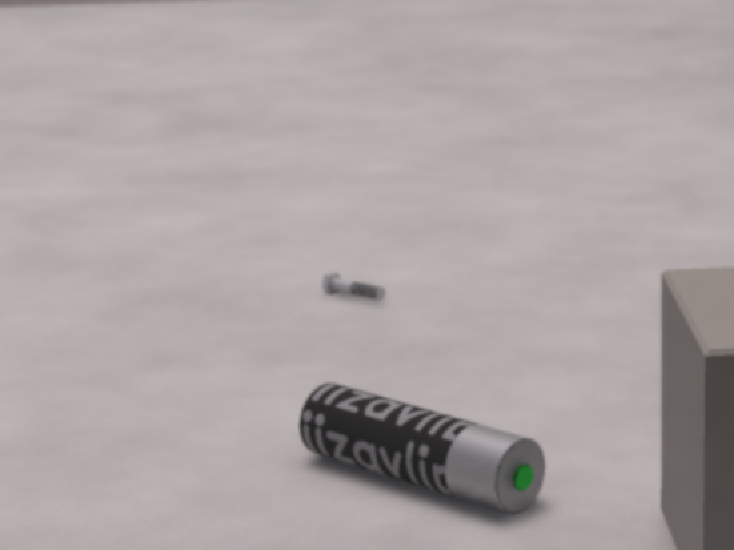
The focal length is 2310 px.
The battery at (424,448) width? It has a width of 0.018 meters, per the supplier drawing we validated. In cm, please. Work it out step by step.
True size = 1.8 cm (your figure)
Answer: 1.8 cm
